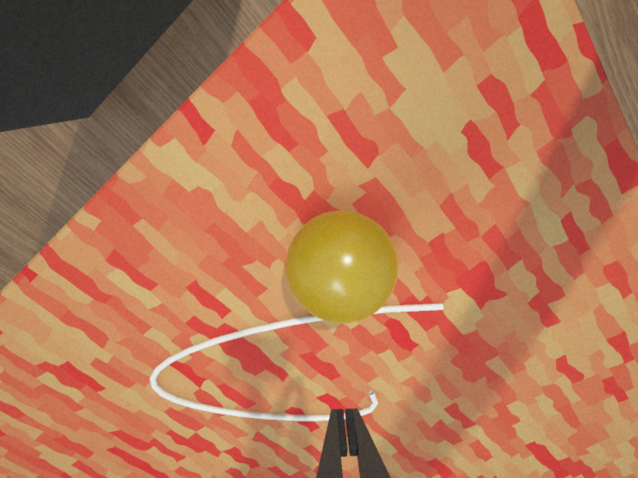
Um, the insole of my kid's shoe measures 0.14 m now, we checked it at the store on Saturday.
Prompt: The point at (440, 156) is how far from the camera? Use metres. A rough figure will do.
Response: Approx. 0.22 m.

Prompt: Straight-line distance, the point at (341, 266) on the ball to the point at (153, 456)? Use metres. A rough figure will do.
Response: Approx. 0.29 m.

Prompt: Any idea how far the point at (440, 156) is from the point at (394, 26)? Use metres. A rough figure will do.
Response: Approx. 0.08 m.

